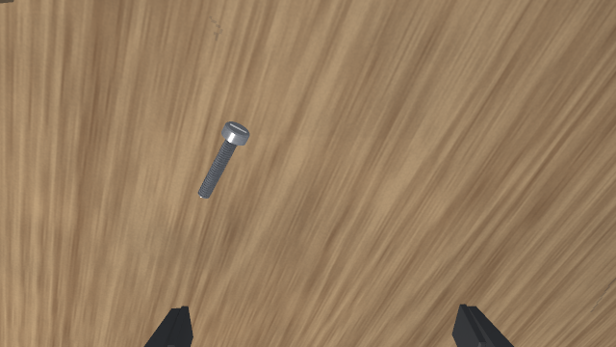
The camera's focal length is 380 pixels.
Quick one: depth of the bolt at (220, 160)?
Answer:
Maybe 11 cm.
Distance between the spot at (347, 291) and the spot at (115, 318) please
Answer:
Roughly 9.2 cm.
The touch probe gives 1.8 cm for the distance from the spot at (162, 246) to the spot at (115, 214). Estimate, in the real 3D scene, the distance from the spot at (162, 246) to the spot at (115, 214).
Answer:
It comes to 1.8 cm.
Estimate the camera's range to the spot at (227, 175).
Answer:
11.5 cm from the camera.
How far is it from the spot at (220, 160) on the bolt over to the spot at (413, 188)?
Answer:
5.9 cm
